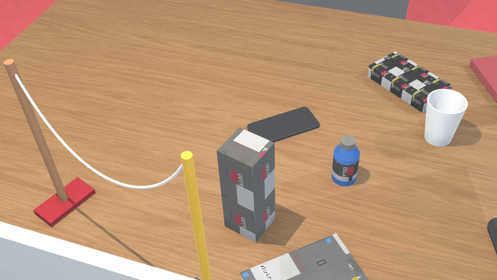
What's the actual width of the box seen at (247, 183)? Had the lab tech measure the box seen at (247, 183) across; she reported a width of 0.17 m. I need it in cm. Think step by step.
True size = 17.0 cm, as given
There's nothing to calculate: the width is 17.0 cm.
